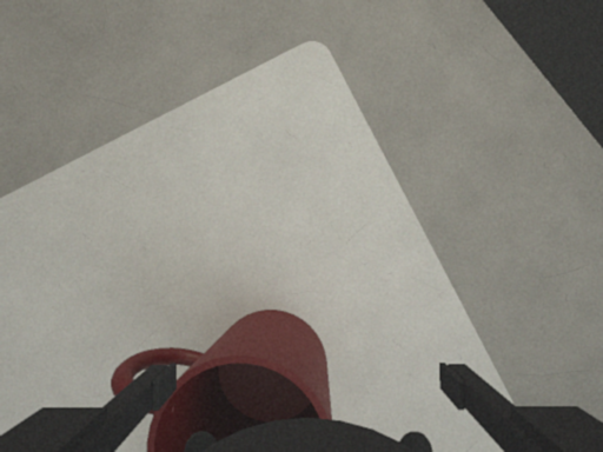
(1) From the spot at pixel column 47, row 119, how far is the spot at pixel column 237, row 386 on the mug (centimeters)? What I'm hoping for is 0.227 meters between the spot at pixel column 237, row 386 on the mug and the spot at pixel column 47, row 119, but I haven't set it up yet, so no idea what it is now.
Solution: ~22.9 cm
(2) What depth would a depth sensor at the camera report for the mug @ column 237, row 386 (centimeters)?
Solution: ~24.5 cm
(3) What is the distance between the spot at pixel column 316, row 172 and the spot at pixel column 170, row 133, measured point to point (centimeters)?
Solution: ~10.5 cm
